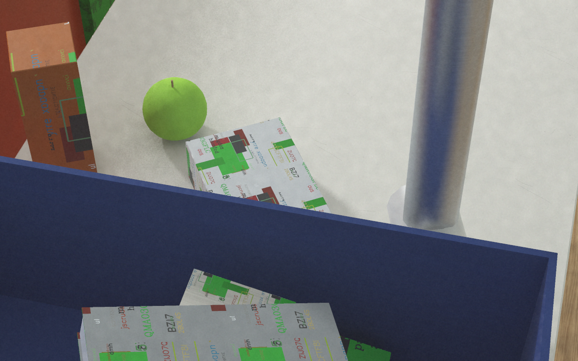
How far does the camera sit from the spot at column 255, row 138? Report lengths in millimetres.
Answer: approx. 1260 mm
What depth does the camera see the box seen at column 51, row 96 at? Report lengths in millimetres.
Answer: approx. 1176 mm
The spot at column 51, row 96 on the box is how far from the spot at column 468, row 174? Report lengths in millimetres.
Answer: approx. 494 mm
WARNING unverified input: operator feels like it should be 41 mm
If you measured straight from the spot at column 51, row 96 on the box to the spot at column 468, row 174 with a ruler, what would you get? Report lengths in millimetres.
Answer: approx. 494 mm
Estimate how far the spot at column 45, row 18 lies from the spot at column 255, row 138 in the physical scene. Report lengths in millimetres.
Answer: approx. 991 mm
